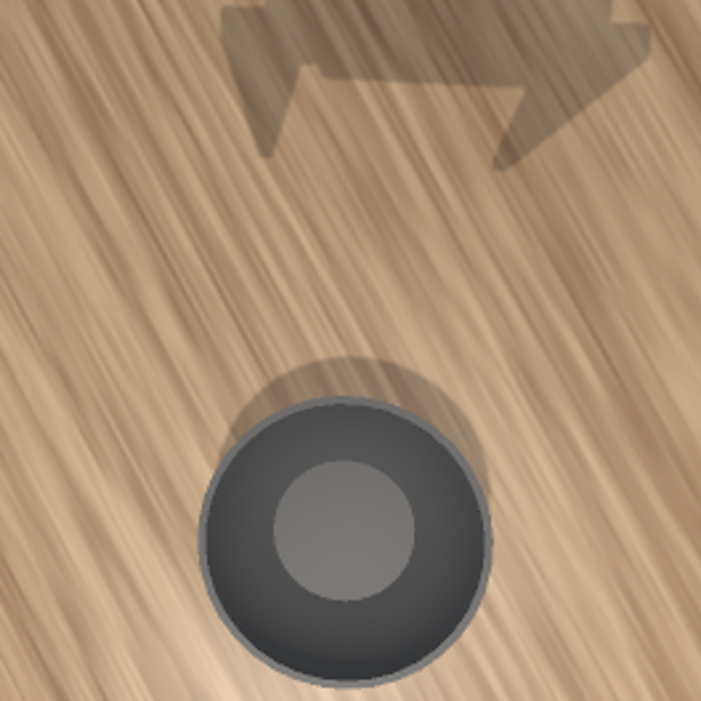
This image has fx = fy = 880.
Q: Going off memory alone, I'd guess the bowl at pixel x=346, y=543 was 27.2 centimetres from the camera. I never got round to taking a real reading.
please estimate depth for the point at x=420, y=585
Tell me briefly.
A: 34.2 centimetres or so.
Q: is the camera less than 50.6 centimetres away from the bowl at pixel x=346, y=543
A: Yes.
